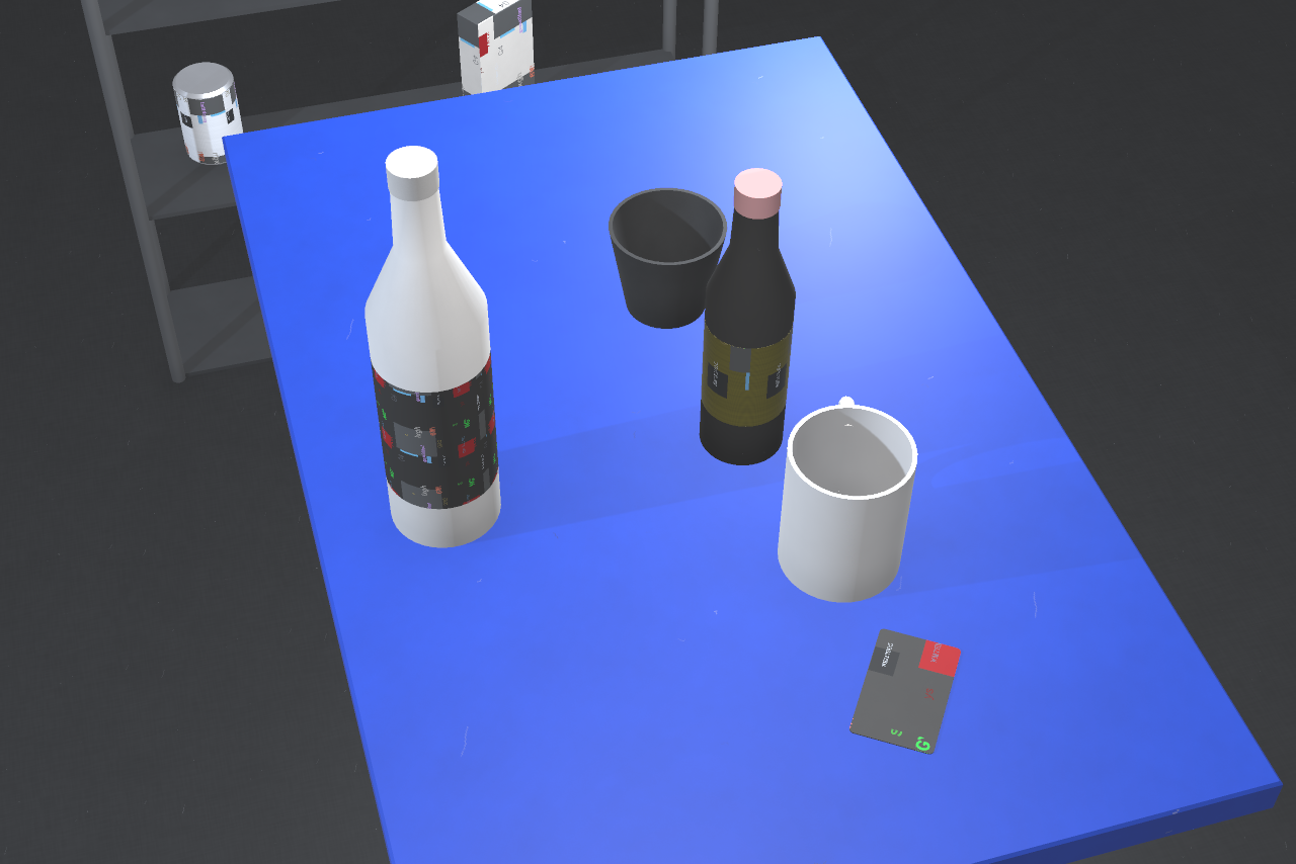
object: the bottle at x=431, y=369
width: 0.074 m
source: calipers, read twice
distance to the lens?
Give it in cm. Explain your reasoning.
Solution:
Actual size ≈ 7.4 cm (from the question)
Edges: (369, 354), (489, 339)
Size in pixels = √((489 − 369)² + (354 − 339)²) = 121 px
Focal length ≈ 1900 px
Depth = focal length × actual size / size in pixels = 1900 × 7.4 / 121 = 116.2 cm
